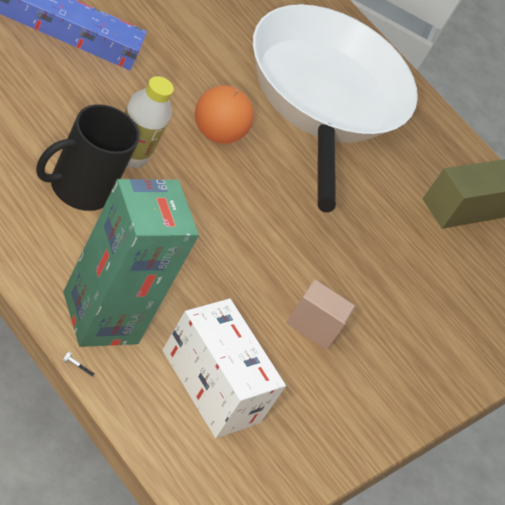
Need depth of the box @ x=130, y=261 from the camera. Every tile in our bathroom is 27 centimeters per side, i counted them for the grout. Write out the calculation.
Real span ≈ 10.1 cm
Edge pixels: (86, 242), (172, 284)
Apparent span = √((172 − 86)² + (284 − 242)²) = 96 px
Focal length ≈ 1520 px
Distance from the camera = focal length × real span / apparent span = 1520 × 10.1 / 96 = 159.9 cm
